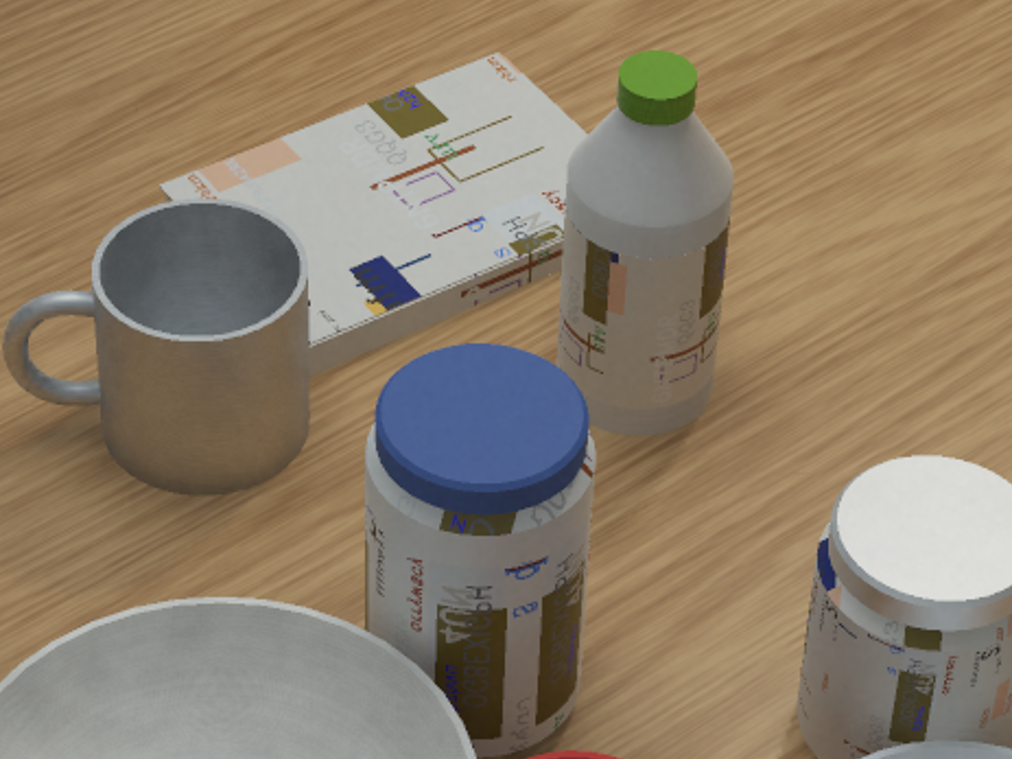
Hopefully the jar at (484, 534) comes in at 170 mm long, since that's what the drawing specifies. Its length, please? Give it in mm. about 154 mm
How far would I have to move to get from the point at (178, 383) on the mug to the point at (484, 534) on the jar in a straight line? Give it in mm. about 190 mm
